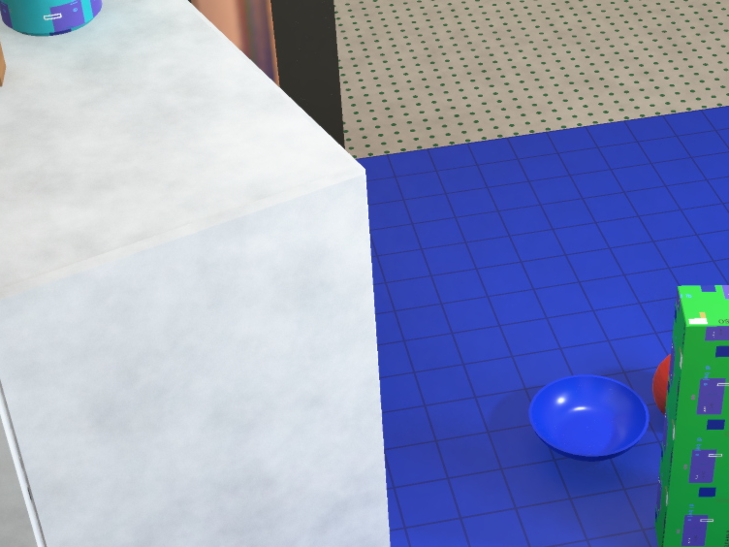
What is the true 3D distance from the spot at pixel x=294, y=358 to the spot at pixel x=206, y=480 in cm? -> 11.9 cm.
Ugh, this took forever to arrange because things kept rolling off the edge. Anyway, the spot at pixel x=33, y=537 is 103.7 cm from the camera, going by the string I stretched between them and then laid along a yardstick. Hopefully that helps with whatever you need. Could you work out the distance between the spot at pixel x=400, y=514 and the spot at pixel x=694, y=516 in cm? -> 28.3 cm.
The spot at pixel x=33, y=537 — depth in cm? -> 103.7 cm.
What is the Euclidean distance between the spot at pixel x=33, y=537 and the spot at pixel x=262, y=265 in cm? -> 25.9 cm.
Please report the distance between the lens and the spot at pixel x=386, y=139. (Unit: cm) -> 342.6 cm.
